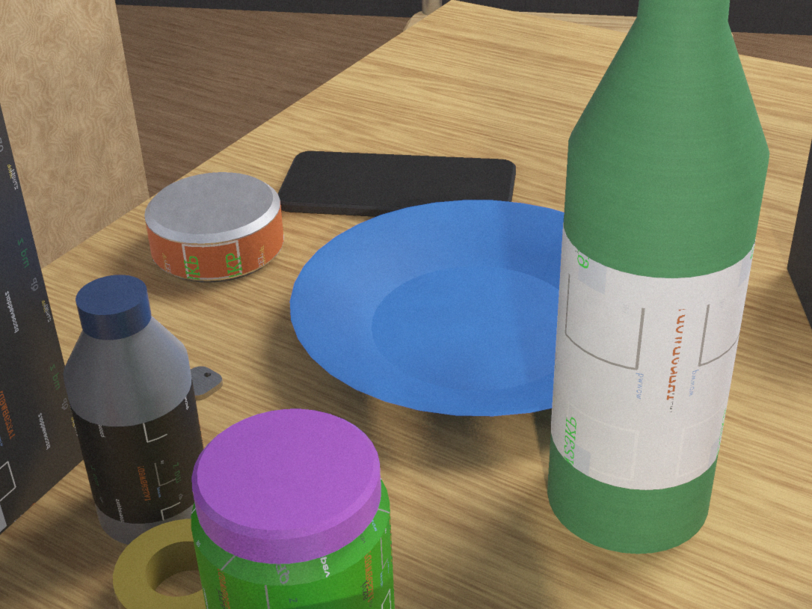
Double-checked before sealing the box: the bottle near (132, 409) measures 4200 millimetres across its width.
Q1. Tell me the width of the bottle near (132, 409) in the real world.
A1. 4200 millimetres can't be right. It looks like about 53 millimetres.

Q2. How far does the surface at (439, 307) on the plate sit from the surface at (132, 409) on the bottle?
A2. The distance is about 239 millimetres.

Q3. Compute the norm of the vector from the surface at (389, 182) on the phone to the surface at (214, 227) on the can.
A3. Roughly 145 millimetres in a straight line.

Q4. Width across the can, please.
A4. Close to 83 millimetres.

